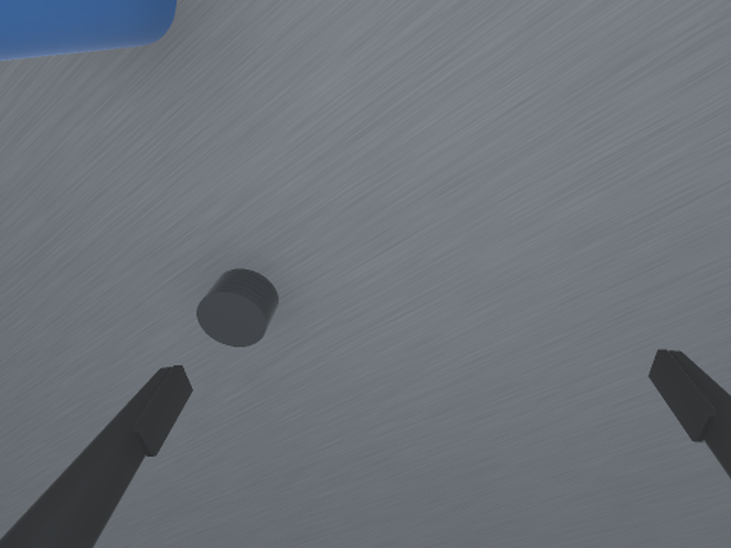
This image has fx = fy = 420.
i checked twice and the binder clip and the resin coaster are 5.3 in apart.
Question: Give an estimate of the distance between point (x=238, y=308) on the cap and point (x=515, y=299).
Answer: 3.7 in.

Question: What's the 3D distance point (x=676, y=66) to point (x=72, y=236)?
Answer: 7.4 in.

